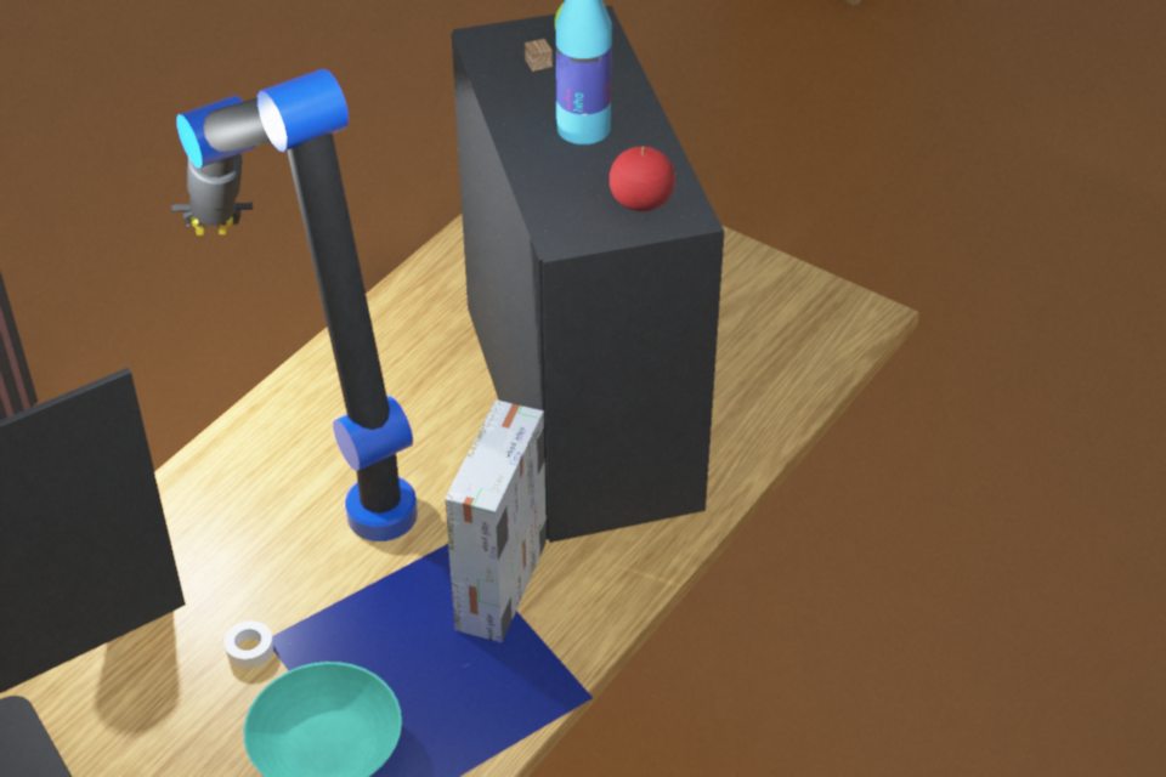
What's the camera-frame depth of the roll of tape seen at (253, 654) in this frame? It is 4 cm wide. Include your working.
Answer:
Real size = 4.0 cm (from the question)
Edges: (225, 645), (272, 645)
Apparent size = 272 - 225 = 47 px
Focal length ~ 1890 px
Distance = focal length * real size / apparent size = 1890 * 4.0 / 47 = 160.9 cm
